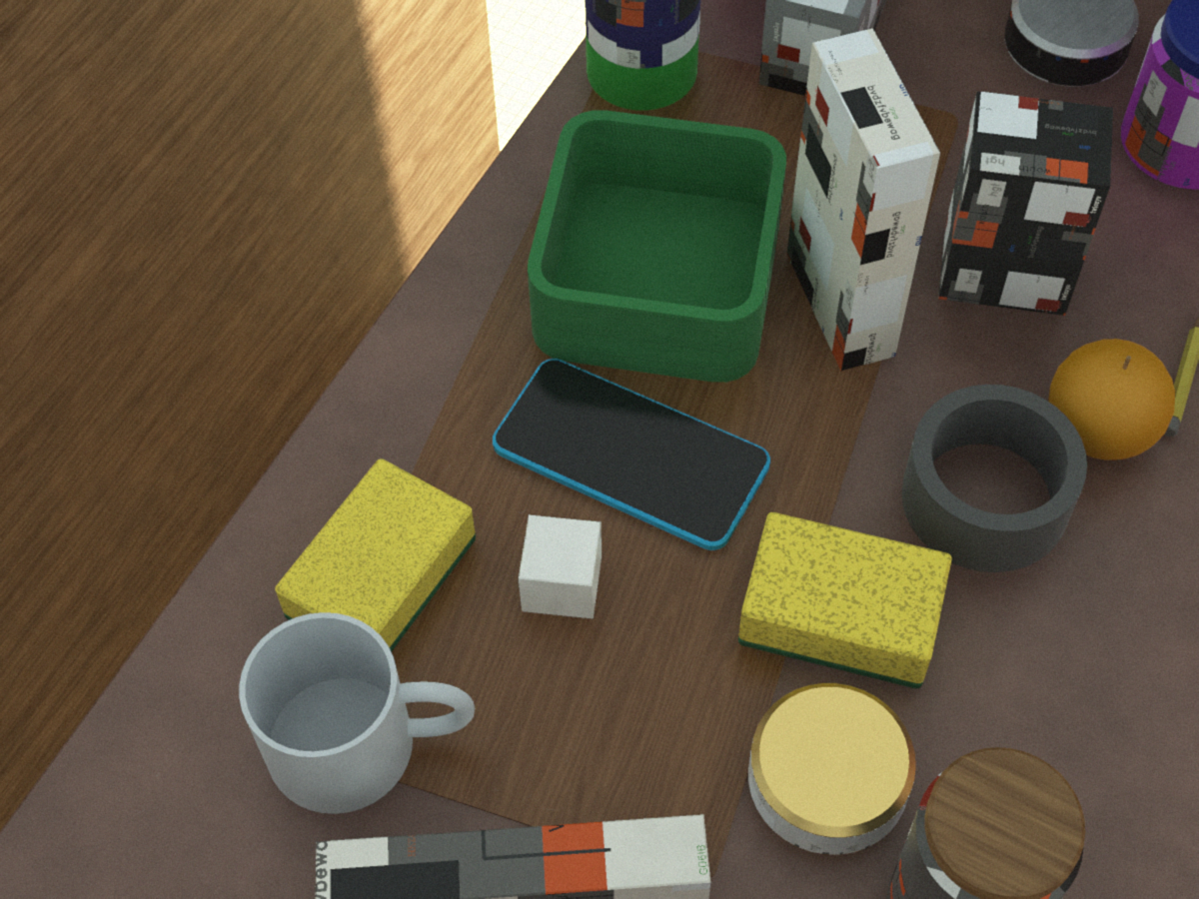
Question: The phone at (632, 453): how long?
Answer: approximately 15.4 cm

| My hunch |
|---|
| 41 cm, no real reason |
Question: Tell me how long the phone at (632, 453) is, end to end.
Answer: approximately 15.4 cm

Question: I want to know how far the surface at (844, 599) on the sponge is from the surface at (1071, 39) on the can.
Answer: approximately 45.7 cm

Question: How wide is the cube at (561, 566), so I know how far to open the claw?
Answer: approximately 4.3 cm

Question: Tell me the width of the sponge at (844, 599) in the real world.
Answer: approximately 10.2 cm

